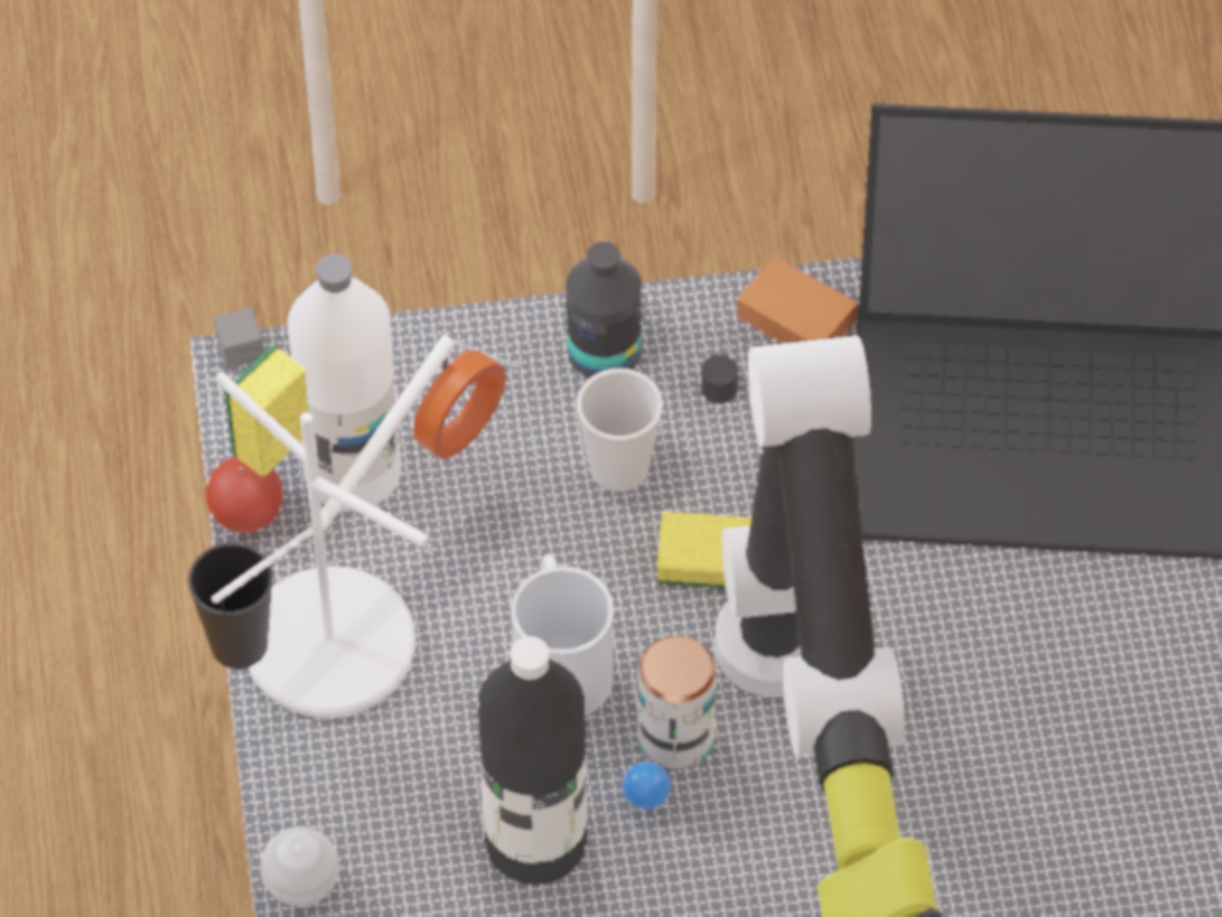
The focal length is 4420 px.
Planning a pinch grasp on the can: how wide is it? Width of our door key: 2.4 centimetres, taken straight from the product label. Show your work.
Depth ~ 375.6 cm
Edge pixels: (640, 700), (713, 703)
Size in pixels = sqrt((713 - 640)**2 + (703 - 700)**2) = 73 px
Actual size = depth * size in pixels / focal length = 375.6 * 73 / 4420 = 6.2 cm
